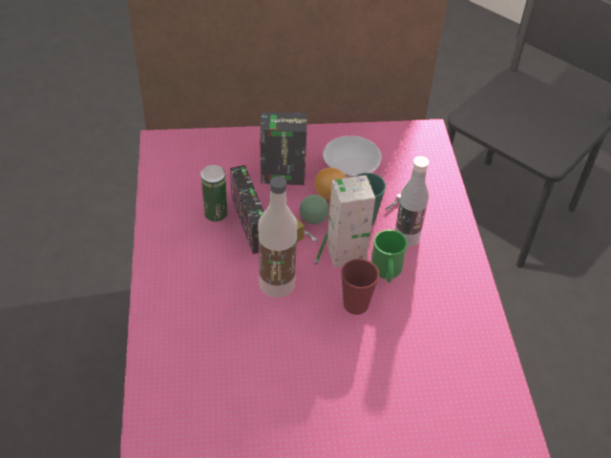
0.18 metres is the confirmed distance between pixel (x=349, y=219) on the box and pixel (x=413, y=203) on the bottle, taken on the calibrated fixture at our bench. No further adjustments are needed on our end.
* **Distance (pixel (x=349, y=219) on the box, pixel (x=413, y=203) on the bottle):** 0.18 metres.
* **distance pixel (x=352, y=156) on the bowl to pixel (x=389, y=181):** 0.14 metres.
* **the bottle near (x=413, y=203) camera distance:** 2.02 metres.
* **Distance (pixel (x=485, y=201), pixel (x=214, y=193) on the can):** 1.95 metres.
